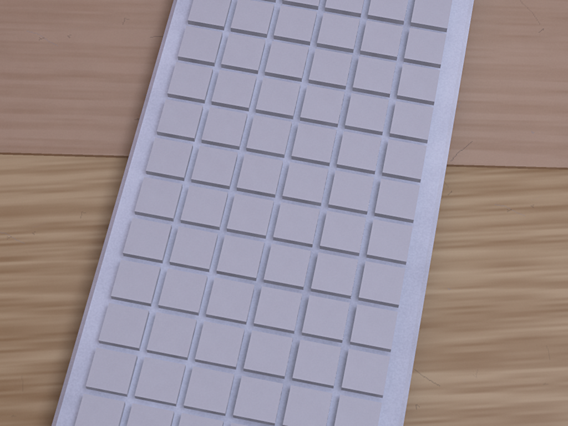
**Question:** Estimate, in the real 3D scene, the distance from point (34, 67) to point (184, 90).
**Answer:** About 73 millimetres.

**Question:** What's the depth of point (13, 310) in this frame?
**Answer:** About 561 millimetres.

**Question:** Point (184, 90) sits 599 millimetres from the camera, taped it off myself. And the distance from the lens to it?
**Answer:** 599 millimetres.

